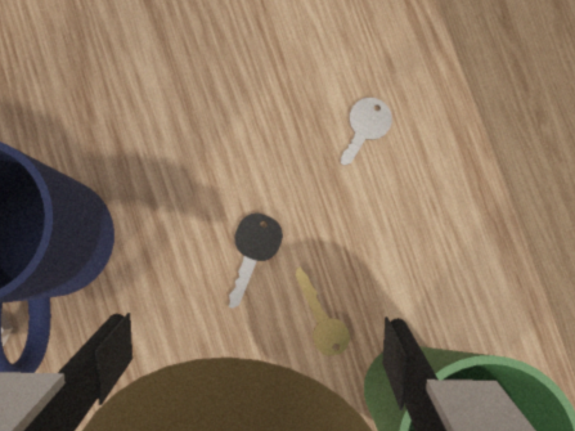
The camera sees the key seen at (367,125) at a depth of 28.5 centimetres.
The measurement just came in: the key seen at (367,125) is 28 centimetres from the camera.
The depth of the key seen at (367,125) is 28 centimetres.
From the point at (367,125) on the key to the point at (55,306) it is 19.5 centimetres.
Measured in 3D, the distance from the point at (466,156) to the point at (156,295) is 19 centimetres.
